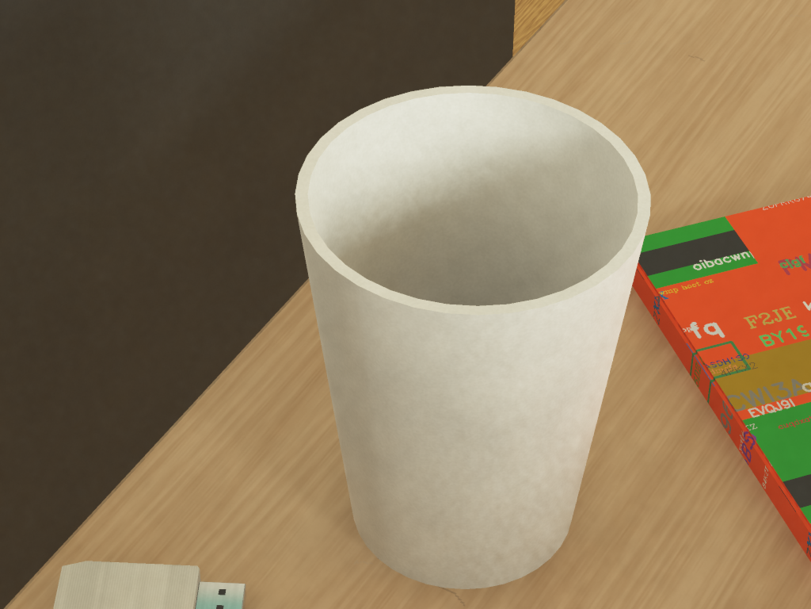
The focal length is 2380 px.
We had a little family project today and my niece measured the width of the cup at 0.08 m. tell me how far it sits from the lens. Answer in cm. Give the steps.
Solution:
Real size = 8.0 cm (your figure)
Opposite edges: (312, 295), (609, 372)
Size in pixels = √((609 − 312)² + (372 − 295)²) = 307 px
Depth = focal length × real size / size in pixels = 2380 × 8.0 / 307 = 62.0 cm
